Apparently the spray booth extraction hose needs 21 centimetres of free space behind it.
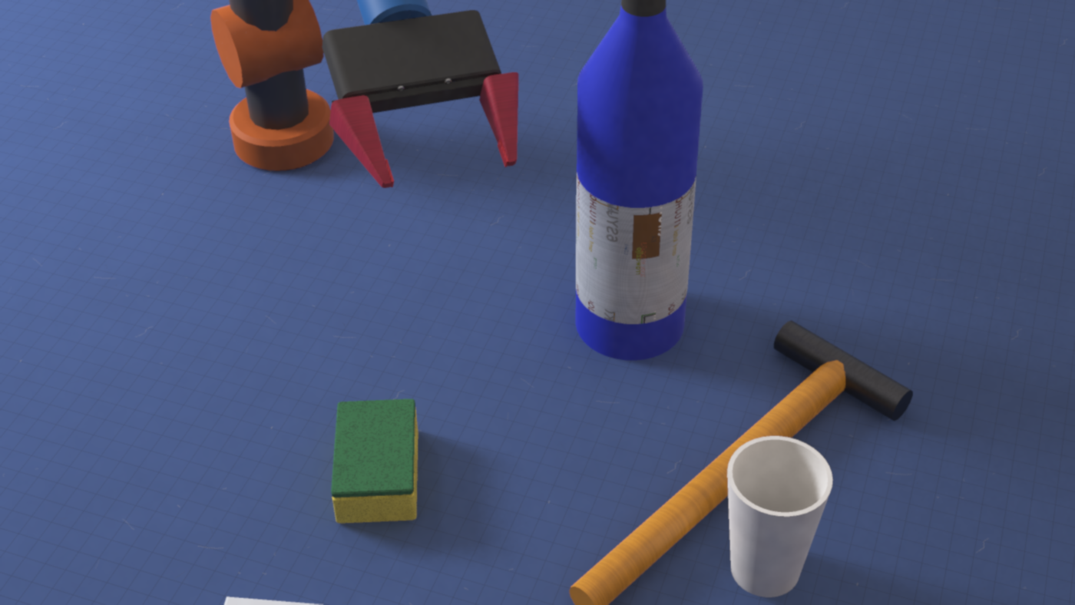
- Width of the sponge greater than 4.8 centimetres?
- Yes
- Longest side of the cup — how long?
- About 11 centimetres
